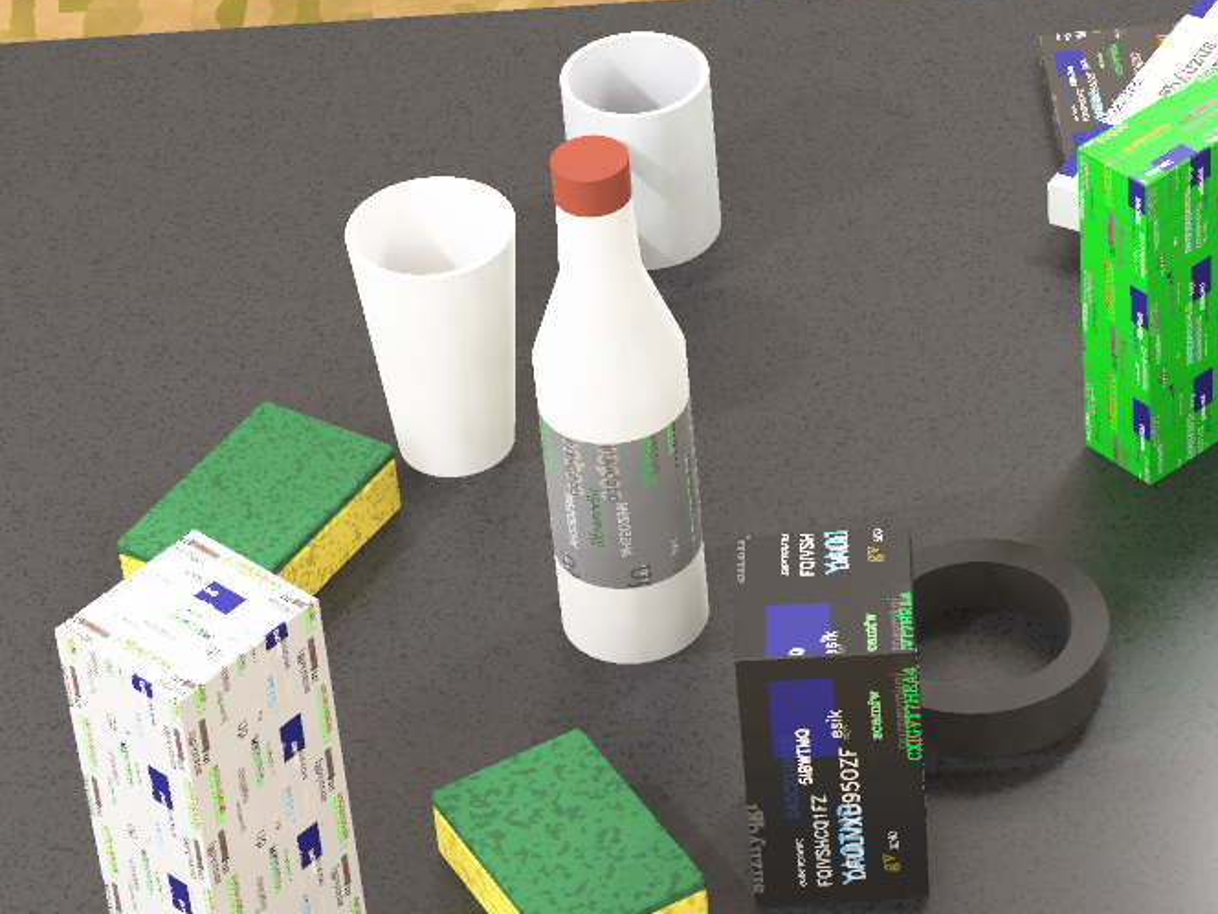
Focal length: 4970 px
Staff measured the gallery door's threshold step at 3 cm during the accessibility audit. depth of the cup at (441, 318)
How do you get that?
Actual size ≈ 12.6 cm
Edge pixels: (430, 178), (430, 474)
Apparent size = 474 - 178 = 296 px
Distance from the camera = focal length × actual size / apparent size = 4970 × 12.6 / 296 = 211.6 cm
